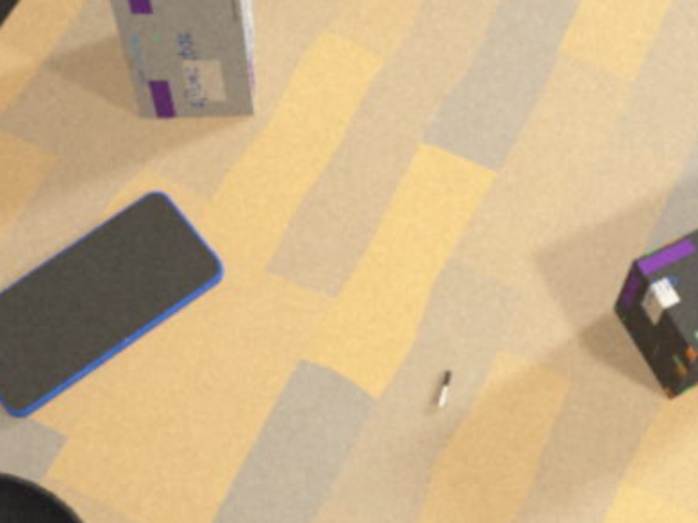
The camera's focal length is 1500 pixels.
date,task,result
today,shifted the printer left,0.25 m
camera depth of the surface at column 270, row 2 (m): 1.014
